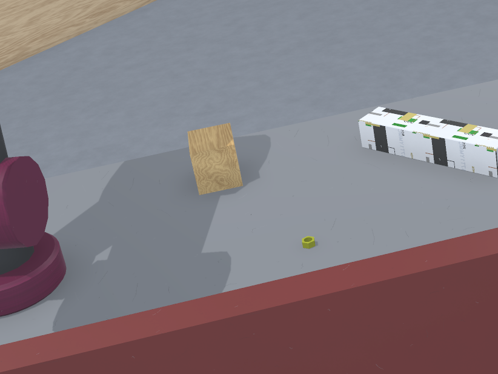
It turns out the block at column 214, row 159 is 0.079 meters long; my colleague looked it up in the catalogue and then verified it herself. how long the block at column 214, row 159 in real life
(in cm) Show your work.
True size = 7.9 cm, as given
There's nothing to calculate: the length is 7.9 cm.
